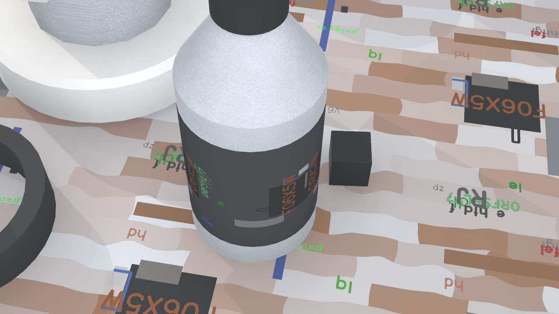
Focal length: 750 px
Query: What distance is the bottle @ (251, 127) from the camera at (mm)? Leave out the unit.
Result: 288
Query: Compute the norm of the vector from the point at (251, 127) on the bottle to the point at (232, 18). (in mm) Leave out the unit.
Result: 44
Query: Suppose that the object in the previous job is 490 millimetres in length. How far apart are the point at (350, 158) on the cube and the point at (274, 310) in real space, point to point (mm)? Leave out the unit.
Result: 87
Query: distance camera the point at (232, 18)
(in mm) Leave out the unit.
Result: 267
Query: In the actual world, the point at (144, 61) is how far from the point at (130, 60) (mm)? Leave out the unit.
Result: 8
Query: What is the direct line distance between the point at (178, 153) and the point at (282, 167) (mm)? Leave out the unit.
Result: 114
